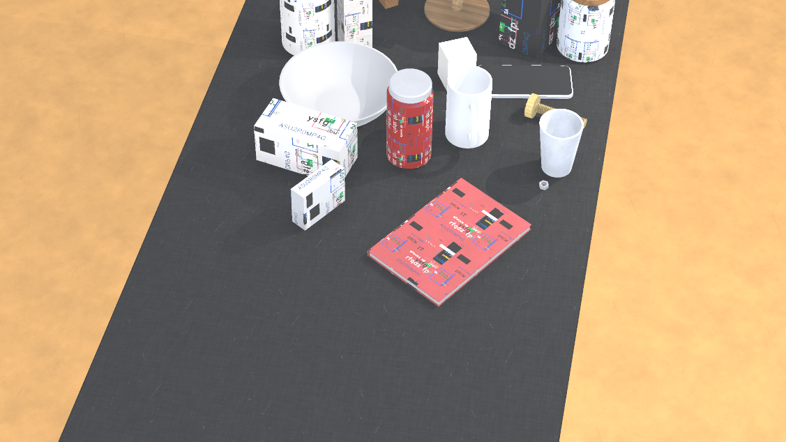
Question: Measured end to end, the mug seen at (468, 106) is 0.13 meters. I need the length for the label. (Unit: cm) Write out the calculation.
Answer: Physical size: about 13.0 cm (given)
No estimate is needed, so the answer is 13.0 cm.
